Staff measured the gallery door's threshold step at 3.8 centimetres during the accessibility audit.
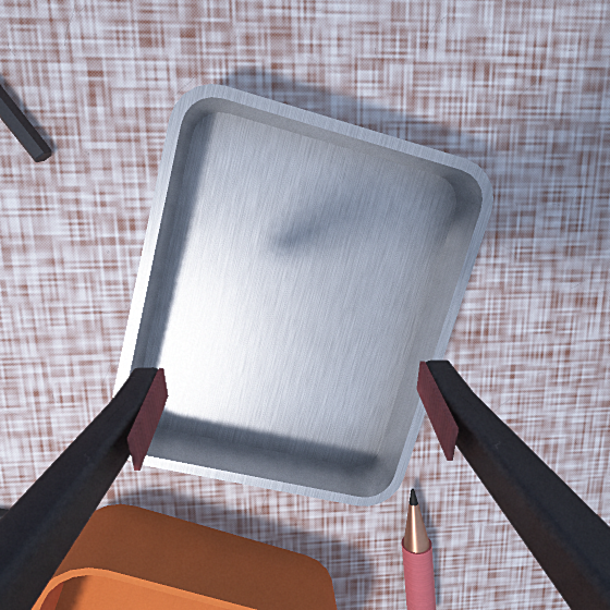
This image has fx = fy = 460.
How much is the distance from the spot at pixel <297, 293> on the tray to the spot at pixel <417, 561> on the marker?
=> 16.8 centimetres.
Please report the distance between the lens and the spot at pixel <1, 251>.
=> 22.5 centimetres.
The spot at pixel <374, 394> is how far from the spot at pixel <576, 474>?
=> 13.9 centimetres.
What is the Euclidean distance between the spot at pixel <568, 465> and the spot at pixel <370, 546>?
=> 12.8 centimetres.
